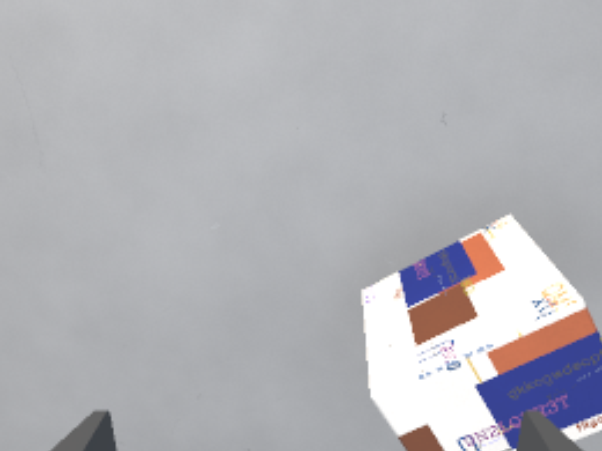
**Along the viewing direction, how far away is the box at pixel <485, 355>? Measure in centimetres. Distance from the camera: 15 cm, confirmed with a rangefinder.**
15

